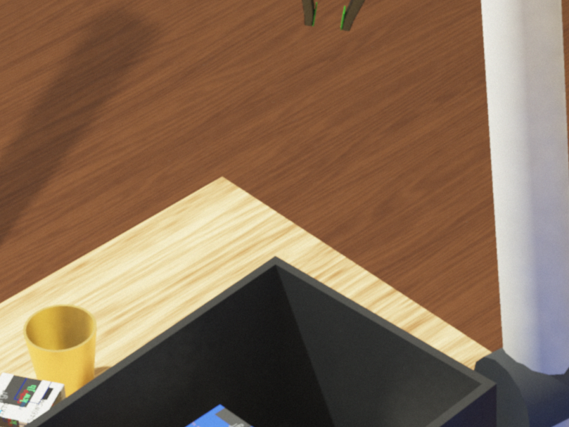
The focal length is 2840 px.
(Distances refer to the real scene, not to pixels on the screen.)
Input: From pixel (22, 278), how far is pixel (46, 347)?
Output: About 1.5 m, straight-line.
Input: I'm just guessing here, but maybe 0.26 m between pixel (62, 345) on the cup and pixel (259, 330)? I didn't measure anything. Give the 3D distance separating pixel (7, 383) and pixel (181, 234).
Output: Close to 0.46 m.
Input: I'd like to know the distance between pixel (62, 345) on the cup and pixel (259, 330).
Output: 0.27 m or so.
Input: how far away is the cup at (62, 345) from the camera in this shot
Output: It's 3.1 m away.
